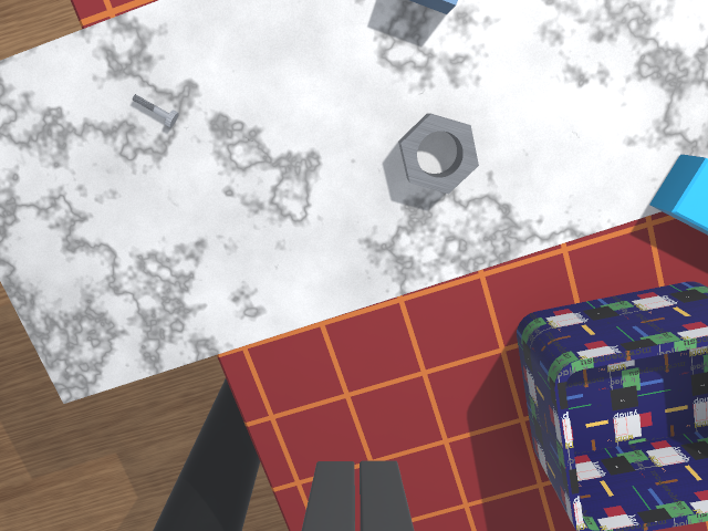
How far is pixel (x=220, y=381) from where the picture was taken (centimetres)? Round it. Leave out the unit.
115
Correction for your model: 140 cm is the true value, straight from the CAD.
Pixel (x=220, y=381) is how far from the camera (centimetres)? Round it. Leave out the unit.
140
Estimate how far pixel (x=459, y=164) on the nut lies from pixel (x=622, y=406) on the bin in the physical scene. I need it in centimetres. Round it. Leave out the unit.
23
